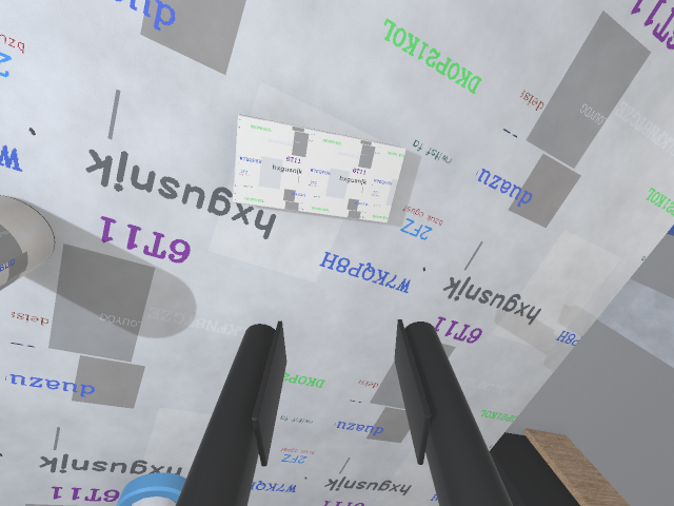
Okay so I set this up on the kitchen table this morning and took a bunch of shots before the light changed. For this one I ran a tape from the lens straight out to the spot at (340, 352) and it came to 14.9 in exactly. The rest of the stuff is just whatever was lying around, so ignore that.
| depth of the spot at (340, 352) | 14.9 in |
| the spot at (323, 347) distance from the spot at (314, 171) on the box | 8.3 in |
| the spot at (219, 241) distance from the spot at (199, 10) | 7.1 in |
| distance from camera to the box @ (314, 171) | 10.5 in |
